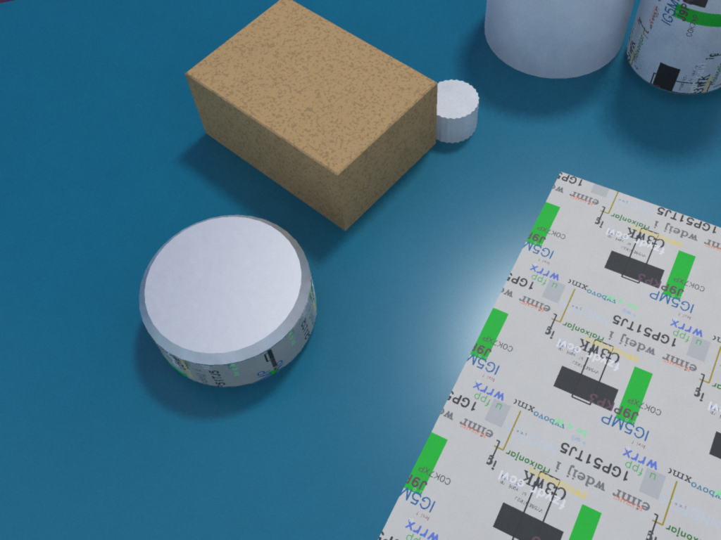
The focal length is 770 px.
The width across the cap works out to 0.9 inches.
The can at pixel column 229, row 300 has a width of 3.2 inches.
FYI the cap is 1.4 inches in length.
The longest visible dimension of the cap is 1.4 inches.
